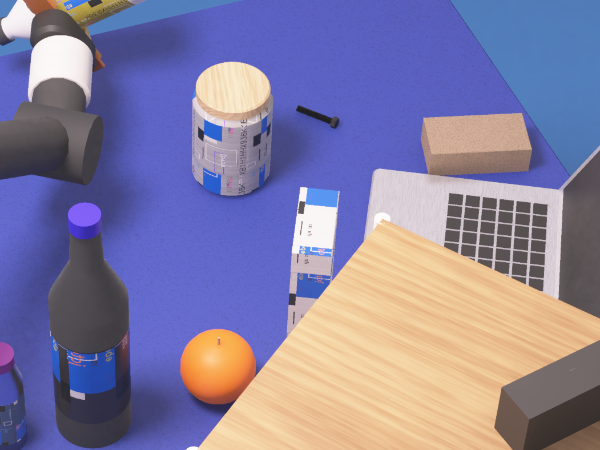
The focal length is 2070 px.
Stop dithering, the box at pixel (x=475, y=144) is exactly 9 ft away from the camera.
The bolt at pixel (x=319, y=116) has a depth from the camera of 9 ft.
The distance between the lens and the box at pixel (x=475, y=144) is 9 ft.
